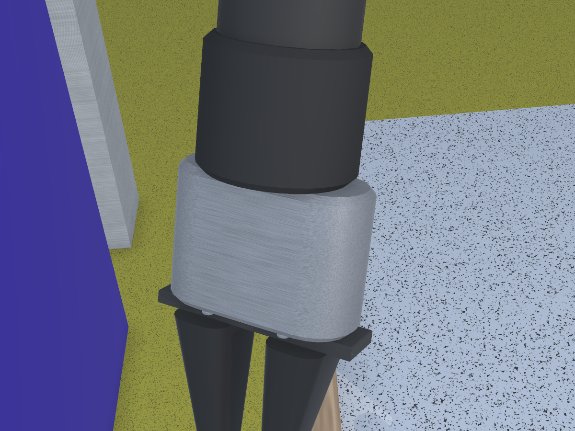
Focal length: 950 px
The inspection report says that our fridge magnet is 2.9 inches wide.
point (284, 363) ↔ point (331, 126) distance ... 3.7 inches.
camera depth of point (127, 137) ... 94.1 inches.
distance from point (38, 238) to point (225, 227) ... 38.7 inches.
